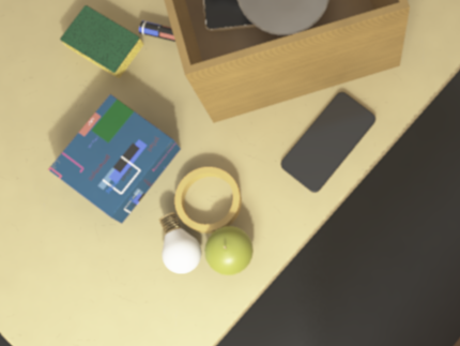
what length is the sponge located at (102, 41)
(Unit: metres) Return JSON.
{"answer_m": 0.111}
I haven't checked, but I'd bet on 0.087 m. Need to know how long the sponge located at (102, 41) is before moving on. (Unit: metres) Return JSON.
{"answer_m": 0.111}
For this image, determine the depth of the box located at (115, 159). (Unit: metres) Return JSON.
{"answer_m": 1.149}
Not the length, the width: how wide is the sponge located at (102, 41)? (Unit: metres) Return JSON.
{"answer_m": 0.069}
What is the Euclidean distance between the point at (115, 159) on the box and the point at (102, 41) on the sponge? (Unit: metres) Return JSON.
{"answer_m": 0.199}
